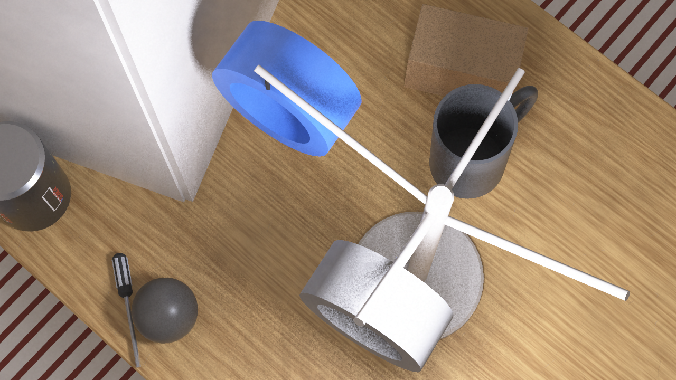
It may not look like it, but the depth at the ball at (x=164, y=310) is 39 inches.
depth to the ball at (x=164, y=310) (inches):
39
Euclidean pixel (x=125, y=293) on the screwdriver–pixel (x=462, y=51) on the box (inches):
15.5
